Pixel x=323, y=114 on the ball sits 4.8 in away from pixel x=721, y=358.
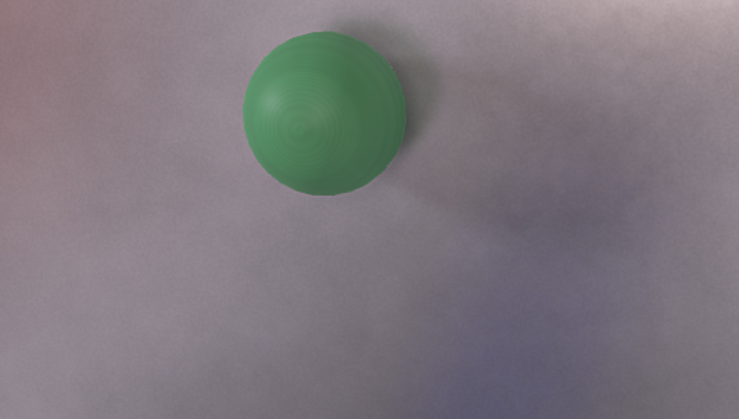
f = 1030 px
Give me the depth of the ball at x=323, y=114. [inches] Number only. 9.2
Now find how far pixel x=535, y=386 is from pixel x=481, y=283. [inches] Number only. 1.3
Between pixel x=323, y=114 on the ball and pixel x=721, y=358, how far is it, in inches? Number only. 4.8
